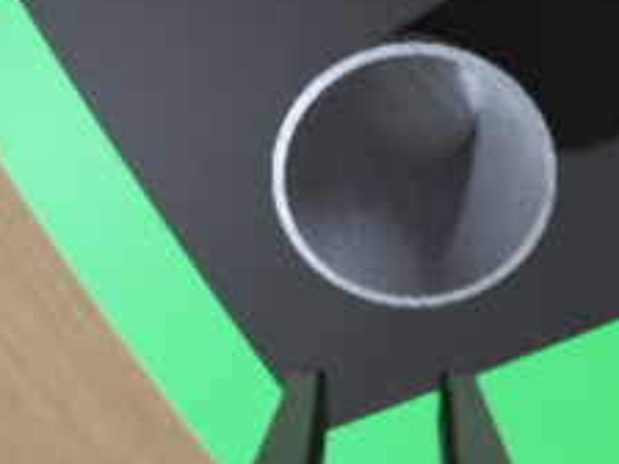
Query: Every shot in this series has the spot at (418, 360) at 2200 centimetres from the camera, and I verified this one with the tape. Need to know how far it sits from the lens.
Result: 2200 centimetres can't be right. It looks like about 33.1 centimetres.
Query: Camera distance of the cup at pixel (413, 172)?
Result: 28.1 centimetres.
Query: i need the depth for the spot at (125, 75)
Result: 28.8 centimetres.
